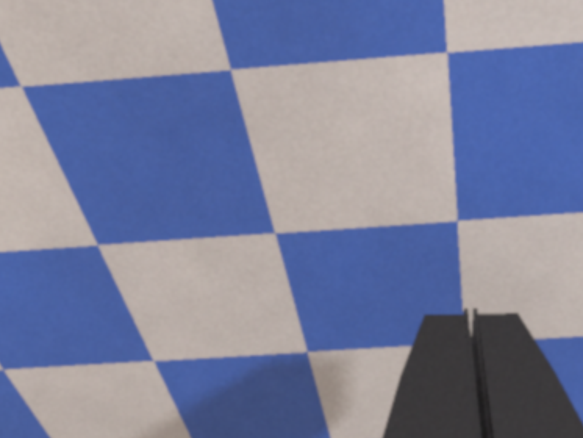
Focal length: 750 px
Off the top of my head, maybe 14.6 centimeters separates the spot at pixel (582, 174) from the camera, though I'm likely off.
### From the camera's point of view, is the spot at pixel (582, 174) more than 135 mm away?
no

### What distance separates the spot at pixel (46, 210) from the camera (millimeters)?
around 134 mm

